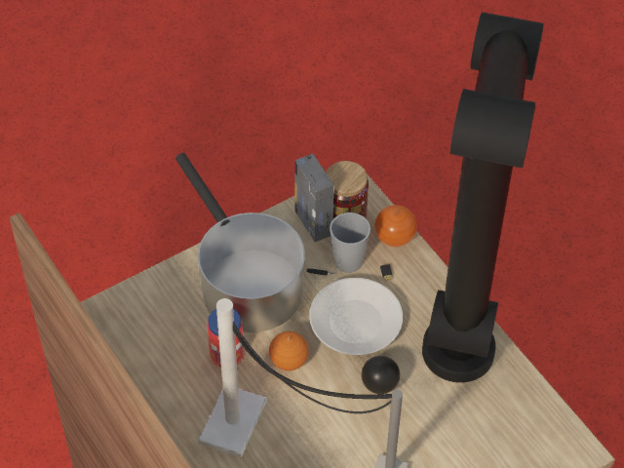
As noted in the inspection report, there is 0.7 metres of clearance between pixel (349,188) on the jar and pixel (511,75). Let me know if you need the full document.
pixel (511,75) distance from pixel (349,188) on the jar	0.7 metres.
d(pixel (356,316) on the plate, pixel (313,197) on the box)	0.3 metres.
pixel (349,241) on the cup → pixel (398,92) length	1.96 metres.
